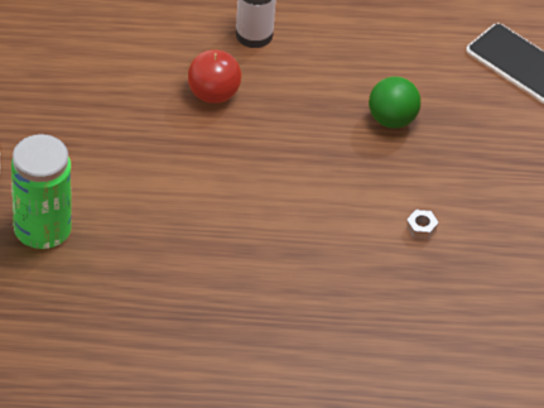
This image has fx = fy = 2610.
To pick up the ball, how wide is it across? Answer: 0.2 feet
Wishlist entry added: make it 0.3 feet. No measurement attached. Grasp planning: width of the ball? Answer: 0.2 feet
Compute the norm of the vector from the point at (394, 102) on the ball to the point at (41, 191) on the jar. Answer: 1.6 feet
